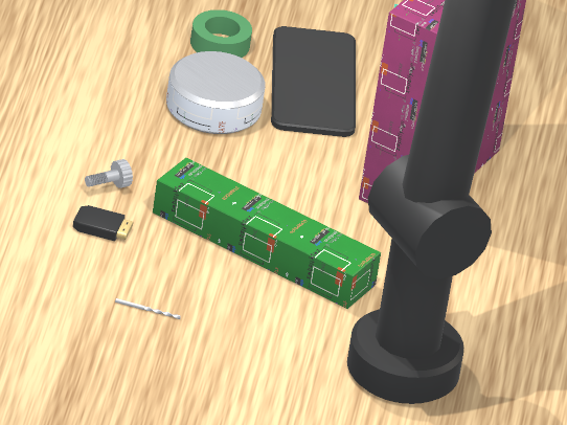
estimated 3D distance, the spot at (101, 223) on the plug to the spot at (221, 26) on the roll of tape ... 0.33 meters
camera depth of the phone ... 4.92 meters
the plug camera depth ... 4.71 meters
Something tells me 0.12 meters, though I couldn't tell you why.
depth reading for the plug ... 4.71 meters
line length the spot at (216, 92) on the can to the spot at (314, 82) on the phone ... 0.12 meters
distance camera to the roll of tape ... 4.97 meters
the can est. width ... 0.08 meters
